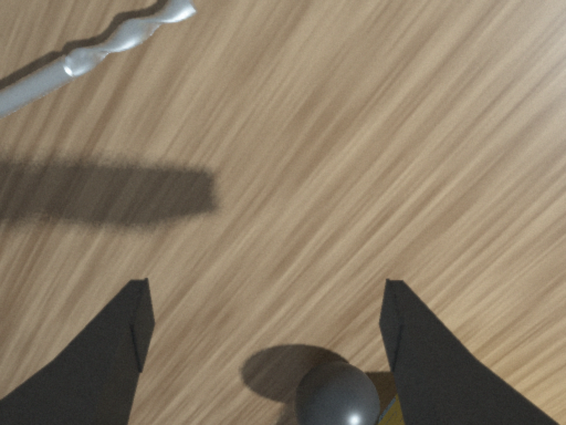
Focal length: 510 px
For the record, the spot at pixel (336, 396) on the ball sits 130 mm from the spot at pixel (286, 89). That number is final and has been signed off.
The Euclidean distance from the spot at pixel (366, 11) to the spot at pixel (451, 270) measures 112 mm.
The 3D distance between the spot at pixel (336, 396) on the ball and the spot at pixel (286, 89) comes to 130 mm.
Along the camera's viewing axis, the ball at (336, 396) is 219 mm out.
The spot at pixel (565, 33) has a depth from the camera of 171 mm.
